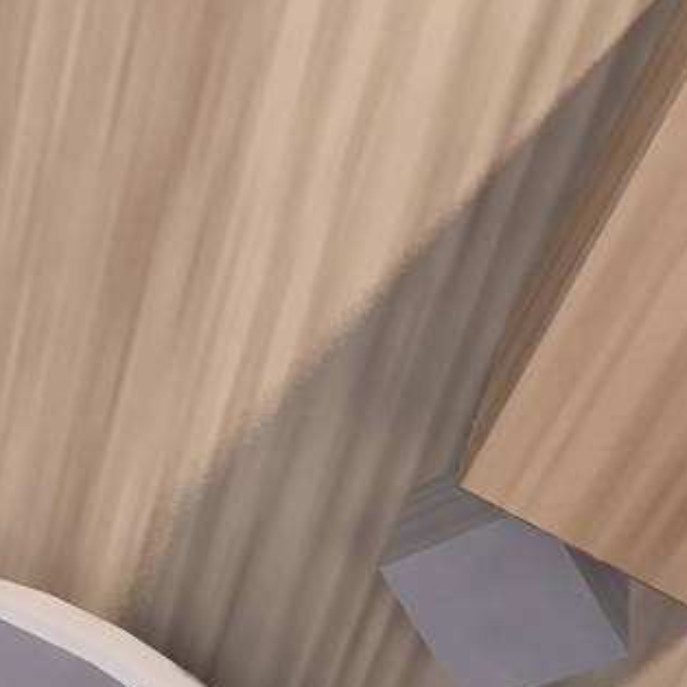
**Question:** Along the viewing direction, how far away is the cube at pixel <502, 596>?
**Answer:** approximately 13 cm

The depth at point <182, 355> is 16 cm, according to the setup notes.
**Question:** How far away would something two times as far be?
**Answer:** 32 cm

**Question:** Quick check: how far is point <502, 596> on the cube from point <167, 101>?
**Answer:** approximately 8.3 cm

